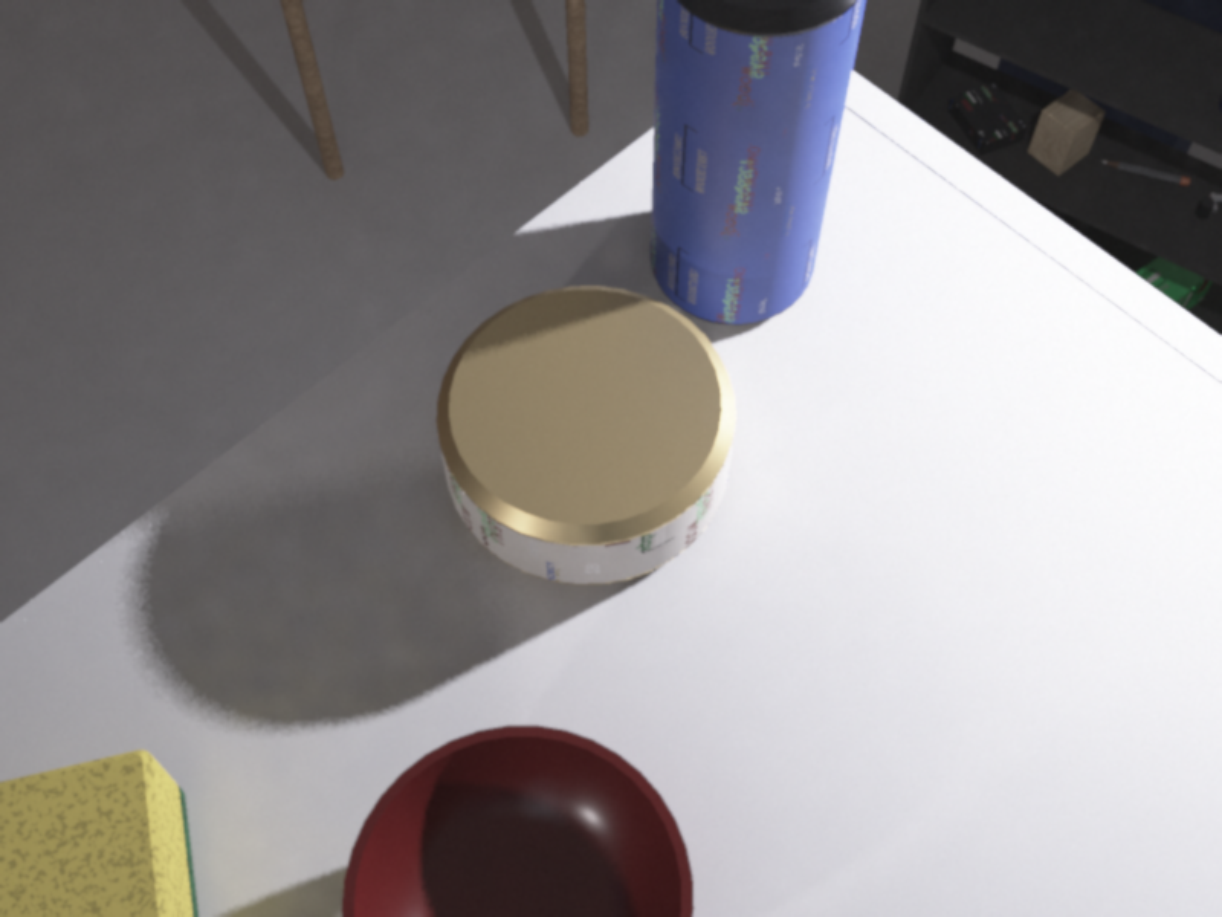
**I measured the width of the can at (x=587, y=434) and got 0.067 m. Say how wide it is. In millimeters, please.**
67 millimeters

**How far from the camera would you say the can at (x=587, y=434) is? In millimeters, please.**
345 millimeters

